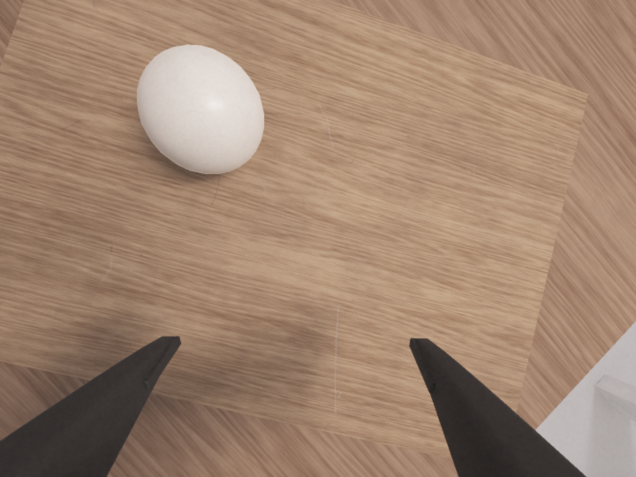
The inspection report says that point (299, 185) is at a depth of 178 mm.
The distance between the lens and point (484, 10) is 197 mm.
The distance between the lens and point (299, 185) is 178 mm.
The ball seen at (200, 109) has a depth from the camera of 115 mm.
